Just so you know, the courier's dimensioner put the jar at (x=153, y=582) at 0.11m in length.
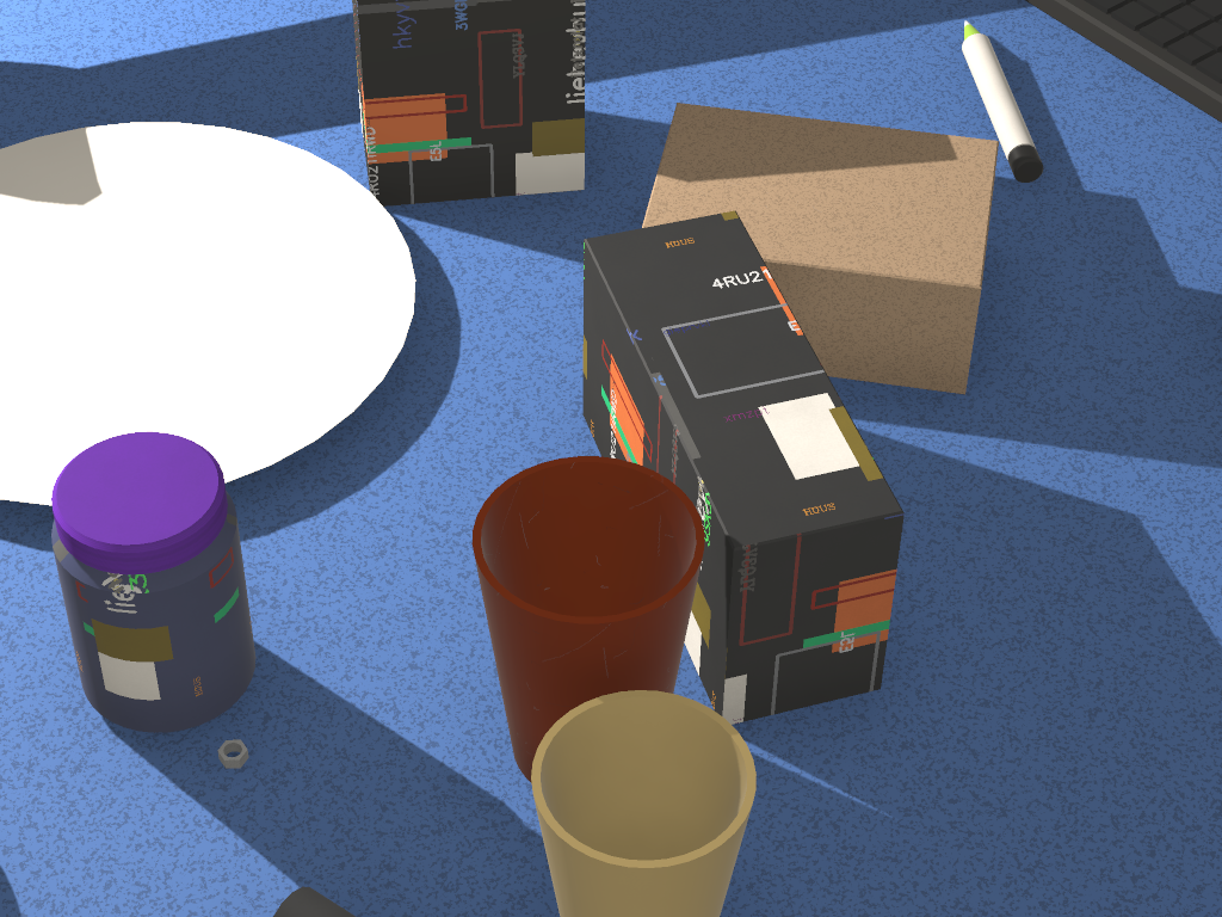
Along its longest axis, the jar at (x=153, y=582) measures 0.11m.
